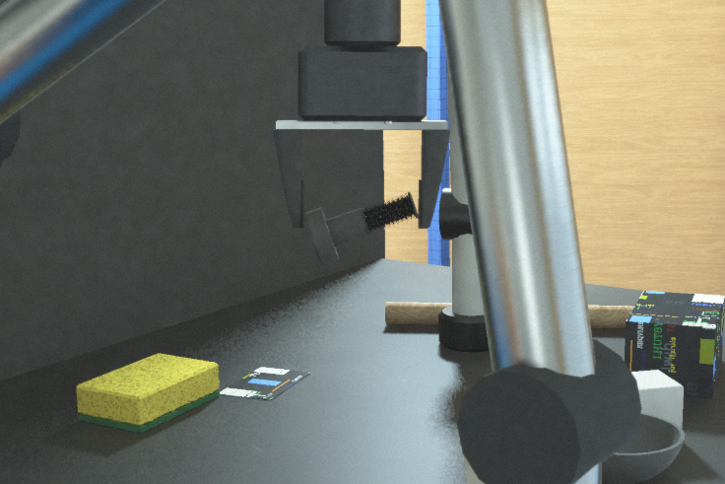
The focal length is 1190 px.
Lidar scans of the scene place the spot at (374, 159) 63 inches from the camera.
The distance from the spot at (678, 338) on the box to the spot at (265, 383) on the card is 14.6 inches.
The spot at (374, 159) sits 63 inches from the camera.
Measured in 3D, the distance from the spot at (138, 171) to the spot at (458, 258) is 13.7 inches.
